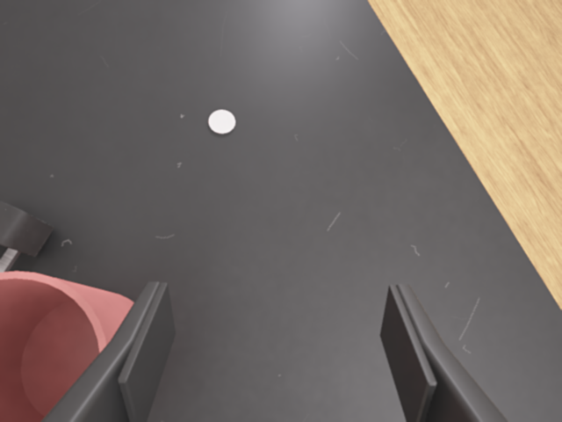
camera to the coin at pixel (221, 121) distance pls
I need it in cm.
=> 30.1 cm
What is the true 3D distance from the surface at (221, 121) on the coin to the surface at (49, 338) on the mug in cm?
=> 19.3 cm
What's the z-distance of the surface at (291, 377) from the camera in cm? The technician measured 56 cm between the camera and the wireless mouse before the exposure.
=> 25.4 cm
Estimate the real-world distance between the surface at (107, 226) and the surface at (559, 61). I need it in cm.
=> 165.6 cm
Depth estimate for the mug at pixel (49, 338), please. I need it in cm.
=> 24.1 cm
